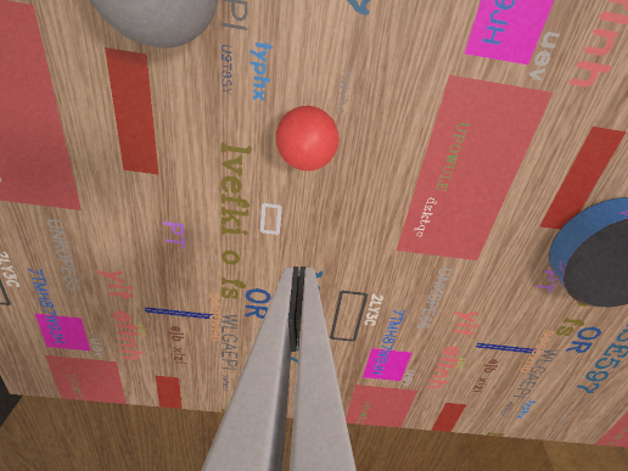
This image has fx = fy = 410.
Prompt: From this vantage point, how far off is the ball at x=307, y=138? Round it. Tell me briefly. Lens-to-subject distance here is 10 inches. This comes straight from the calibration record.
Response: The distance from the camera to the ball at x=307, y=138 is 10 inches.

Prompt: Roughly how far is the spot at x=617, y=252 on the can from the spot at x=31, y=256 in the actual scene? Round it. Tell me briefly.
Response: From the spot at x=617, y=252 on the can to the spot at x=31, y=256 it is 19 inches.

